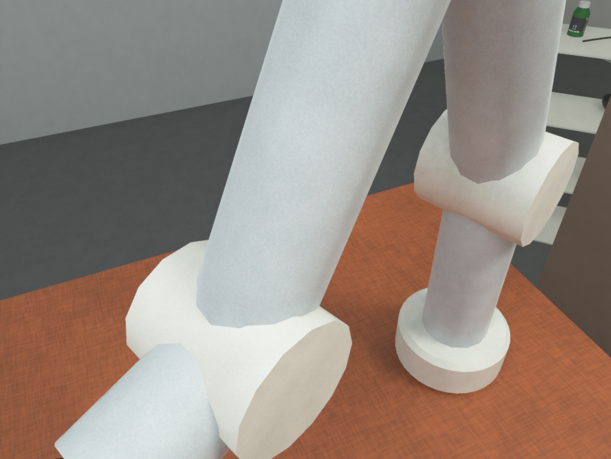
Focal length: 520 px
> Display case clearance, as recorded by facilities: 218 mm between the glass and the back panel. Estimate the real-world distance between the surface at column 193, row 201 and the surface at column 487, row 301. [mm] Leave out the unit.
1882
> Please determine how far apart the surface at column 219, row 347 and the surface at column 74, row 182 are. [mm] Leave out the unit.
2294
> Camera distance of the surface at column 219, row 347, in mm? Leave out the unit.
181
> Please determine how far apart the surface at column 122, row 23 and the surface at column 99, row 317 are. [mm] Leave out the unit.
2289
